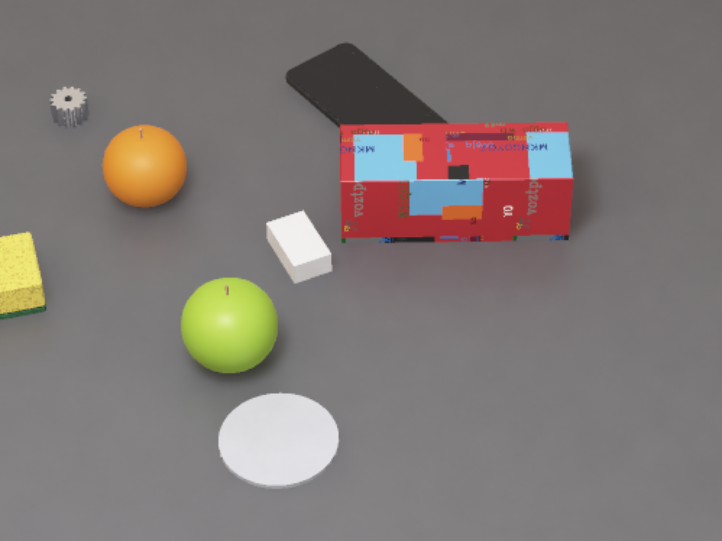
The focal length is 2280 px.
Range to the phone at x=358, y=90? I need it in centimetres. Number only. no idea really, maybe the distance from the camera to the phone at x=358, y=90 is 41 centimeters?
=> 209
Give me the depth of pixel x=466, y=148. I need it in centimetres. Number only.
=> 194
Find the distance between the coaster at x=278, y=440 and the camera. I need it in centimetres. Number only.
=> 181
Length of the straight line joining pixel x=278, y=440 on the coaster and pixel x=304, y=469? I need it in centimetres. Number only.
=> 4
